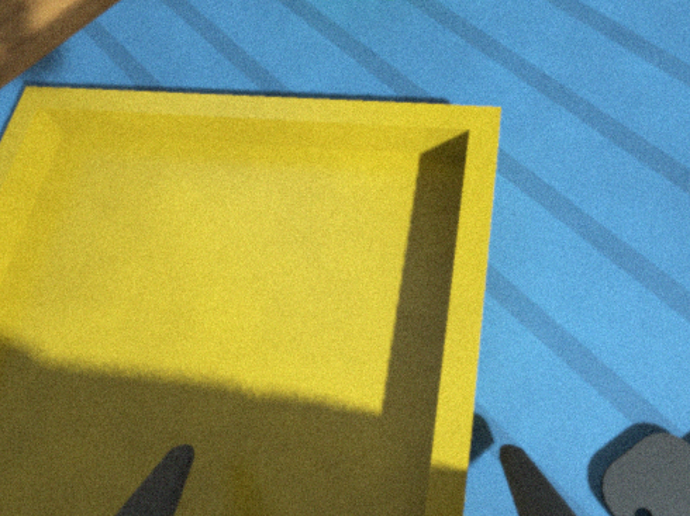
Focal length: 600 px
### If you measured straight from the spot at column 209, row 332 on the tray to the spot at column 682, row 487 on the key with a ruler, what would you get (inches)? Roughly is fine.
About 5 inches.

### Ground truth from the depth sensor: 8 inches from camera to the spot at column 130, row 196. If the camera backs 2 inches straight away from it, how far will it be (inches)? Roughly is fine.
10 inches.

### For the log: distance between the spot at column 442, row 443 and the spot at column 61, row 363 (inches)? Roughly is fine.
About 5 inches.

